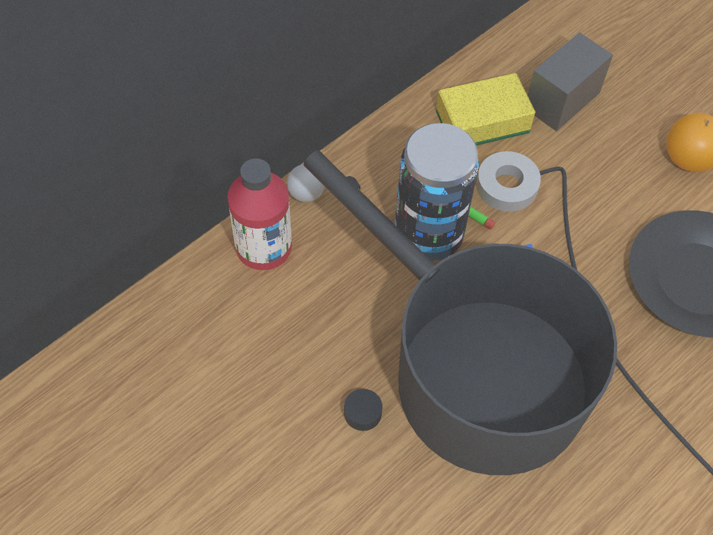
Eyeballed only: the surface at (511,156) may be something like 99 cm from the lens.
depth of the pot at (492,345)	107.3 cm.
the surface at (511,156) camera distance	117.8 cm.
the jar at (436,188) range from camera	101 cm.
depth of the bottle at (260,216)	103 cm.
